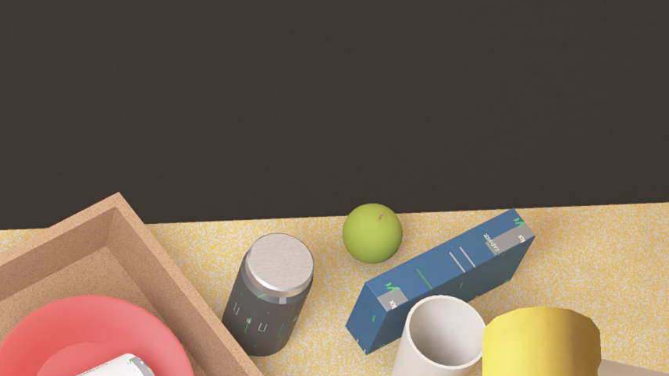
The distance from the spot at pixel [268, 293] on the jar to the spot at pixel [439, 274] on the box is 0.18 metres.
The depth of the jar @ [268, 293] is 1.91 metres.
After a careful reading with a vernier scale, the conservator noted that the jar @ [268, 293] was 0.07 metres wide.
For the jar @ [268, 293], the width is 0.07 metres.
